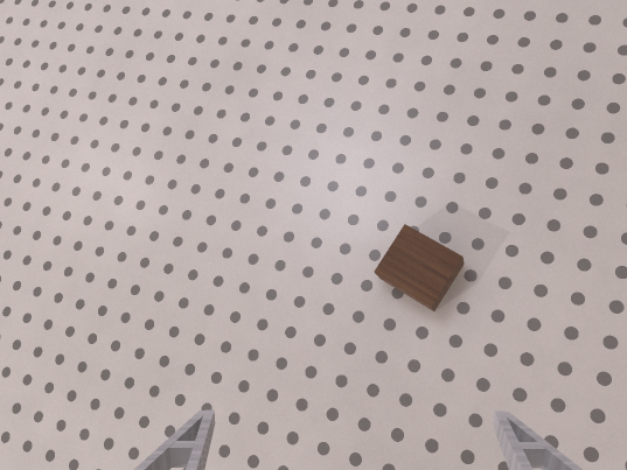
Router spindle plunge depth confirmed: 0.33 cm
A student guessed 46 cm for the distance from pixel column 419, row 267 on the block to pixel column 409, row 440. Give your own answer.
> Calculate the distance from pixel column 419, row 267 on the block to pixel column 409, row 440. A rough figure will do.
9 cm.
